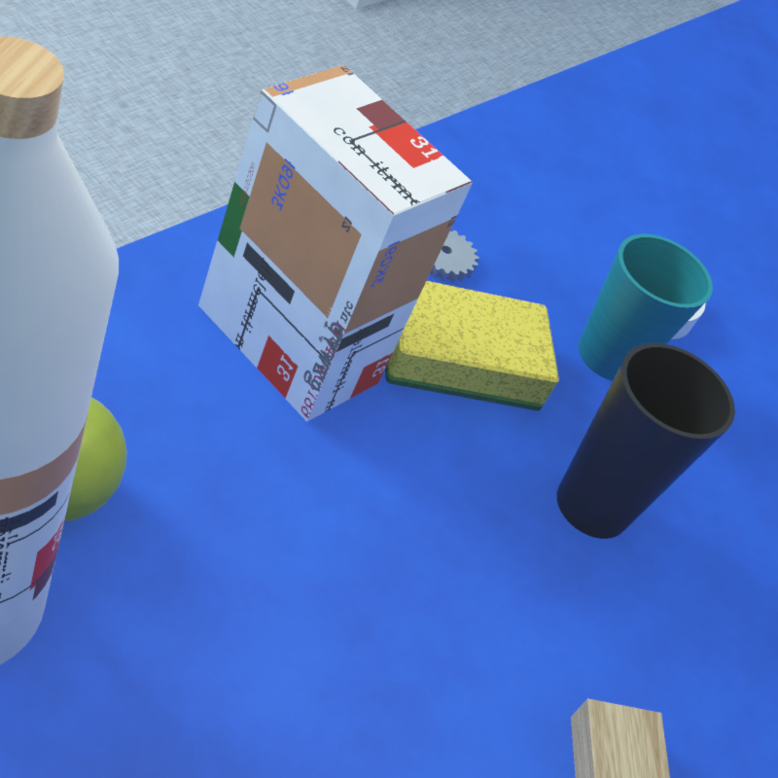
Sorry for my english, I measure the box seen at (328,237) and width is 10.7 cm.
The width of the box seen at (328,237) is 10.7 cm.
